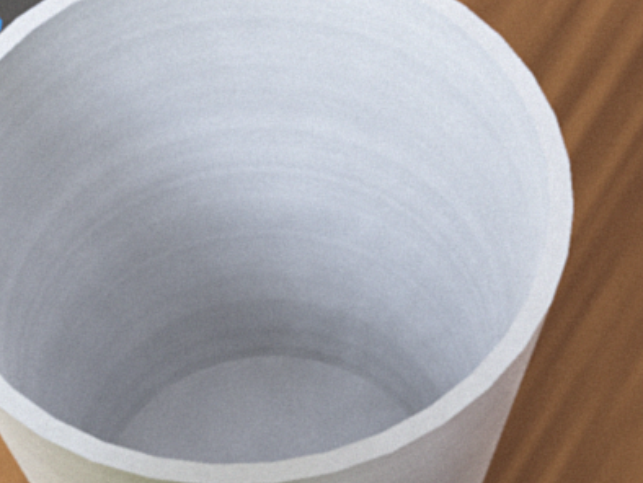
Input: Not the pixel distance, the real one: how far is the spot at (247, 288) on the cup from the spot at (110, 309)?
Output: Around 25 mm
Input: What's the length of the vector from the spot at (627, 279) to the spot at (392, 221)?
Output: Around 64 mm
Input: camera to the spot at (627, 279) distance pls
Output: Around 439 mm
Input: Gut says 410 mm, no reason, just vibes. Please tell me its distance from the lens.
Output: Around 439 mm
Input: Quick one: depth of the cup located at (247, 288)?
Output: Around 414 mm
